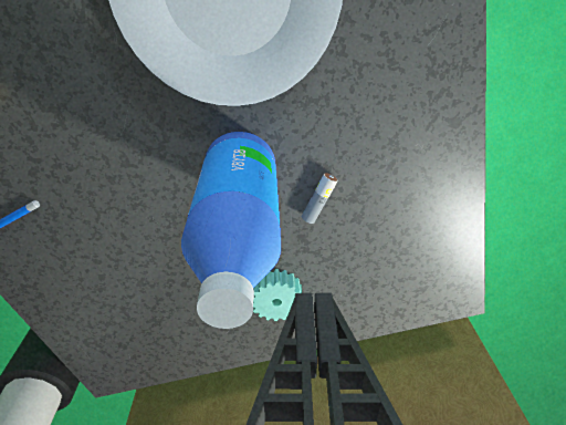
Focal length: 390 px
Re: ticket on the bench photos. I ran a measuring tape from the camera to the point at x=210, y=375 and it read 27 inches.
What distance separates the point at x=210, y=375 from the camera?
That's 27 inches.
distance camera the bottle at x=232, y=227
9.8 inches.
